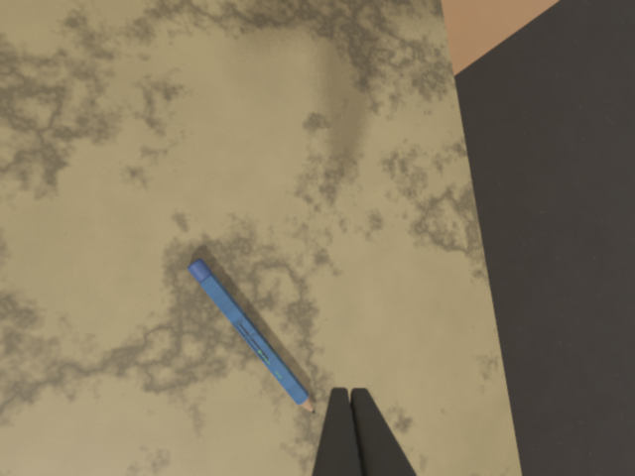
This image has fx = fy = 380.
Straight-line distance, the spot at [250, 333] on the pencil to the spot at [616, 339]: 548 millimetres.
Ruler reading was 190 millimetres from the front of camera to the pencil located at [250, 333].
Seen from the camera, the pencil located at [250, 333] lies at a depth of 190 millimetres.
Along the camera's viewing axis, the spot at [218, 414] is 188 millimetres out.
